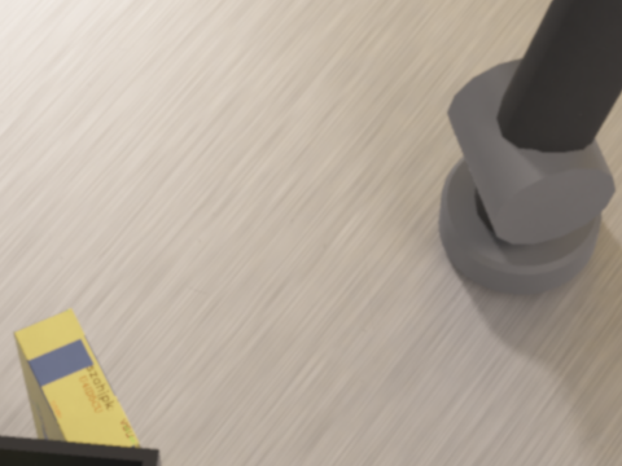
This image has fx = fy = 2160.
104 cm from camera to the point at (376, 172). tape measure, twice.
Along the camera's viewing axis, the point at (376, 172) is 104 cm out.
